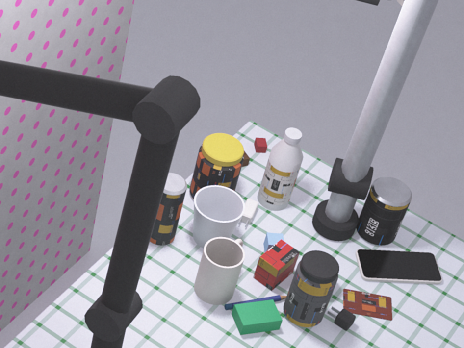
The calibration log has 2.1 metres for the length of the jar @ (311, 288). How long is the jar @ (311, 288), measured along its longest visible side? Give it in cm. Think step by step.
2.1 metres can't be right, so I'll go by the picture.
Distance ≈ 206.2 cm
Edges: (298, 325), (325, 251)
Size in pixels = √((325 - 298)² + (325 - 251)²) = 79 px
Focal length ≈ 1250 px
True size = distance · size in pixels / focal length = 206.2 · 79 / 1250 = 13.0 cm
